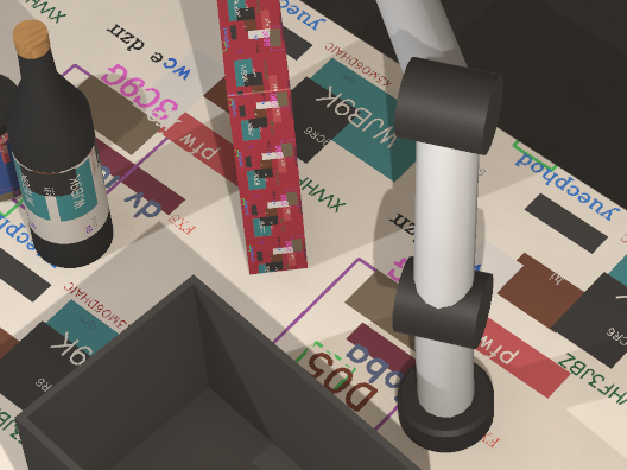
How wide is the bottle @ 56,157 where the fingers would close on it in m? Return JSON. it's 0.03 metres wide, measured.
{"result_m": 0.03}

